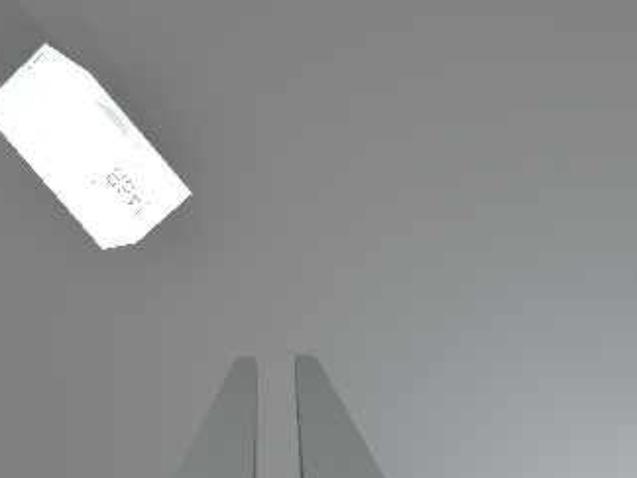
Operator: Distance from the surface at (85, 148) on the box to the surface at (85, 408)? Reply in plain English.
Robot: As the crow flies, the surface at (85, 148) on the box to the surface at (85, 408) is 115 mm.
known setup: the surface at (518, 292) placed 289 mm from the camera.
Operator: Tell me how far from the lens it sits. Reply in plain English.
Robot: Seen from the camera, the surface at (518, 292) lies at a depth of 289 mm.
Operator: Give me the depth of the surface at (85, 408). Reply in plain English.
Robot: The range from the camera to the surface at (85, 408) is 285 mm.
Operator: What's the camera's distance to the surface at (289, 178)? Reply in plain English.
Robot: The surface at (289, 178) sits 284 mm from the camera.
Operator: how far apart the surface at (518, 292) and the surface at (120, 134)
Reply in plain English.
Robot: Measured point to point, the surface at (518, 292) and the surface at (120, 134) are 172 mm apart.
